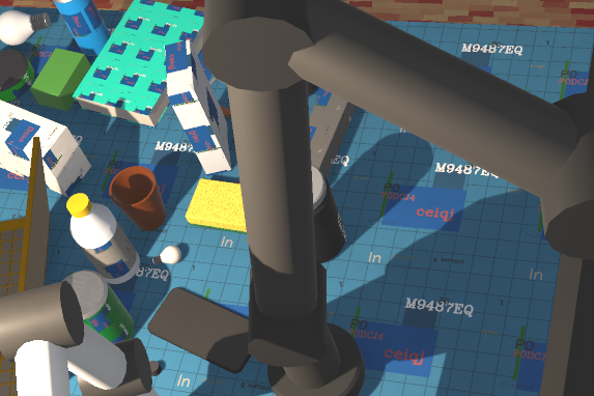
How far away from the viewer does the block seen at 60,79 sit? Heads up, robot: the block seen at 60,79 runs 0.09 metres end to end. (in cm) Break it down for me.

Real span ~ 9.0 cm (given)
Opposite edges: (46, 106), (72, 52)
Span in the image = sqrt((72 - 46)**2 + (106 - 52)**2) = 60 px
Focal length ~ 1240 px
Depth = focal length * real span / span in the image = 1240 * 9.0 / 60 = 186.0 cm
